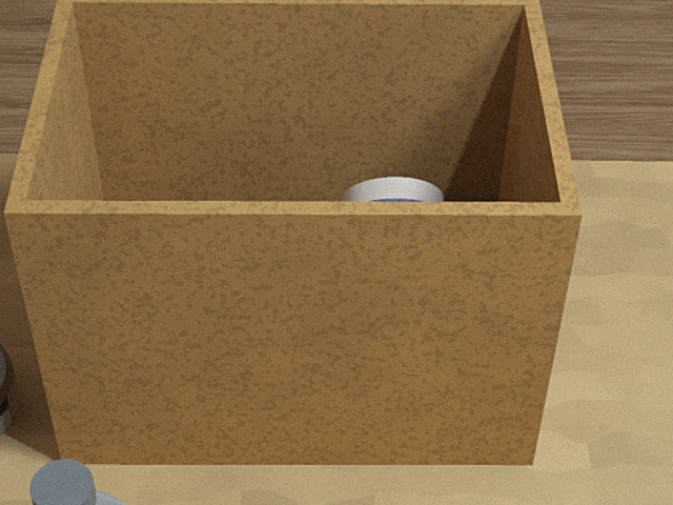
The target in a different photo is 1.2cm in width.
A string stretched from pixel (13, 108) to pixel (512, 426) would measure 147cm.
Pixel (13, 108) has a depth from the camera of 210cm.
